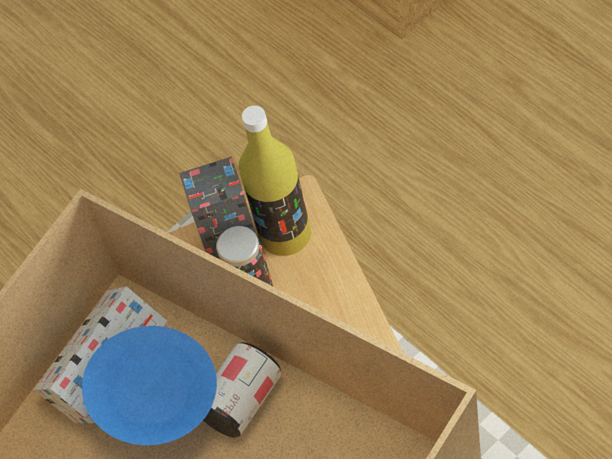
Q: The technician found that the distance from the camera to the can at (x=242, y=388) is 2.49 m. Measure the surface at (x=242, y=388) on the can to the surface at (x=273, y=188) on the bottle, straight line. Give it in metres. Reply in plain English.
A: Straight-line distance, the surface at (x=242, y=388) on the can to the surface at (x=273, y=188) on the bottle: 0.32 m.
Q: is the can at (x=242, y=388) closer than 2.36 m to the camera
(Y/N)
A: N
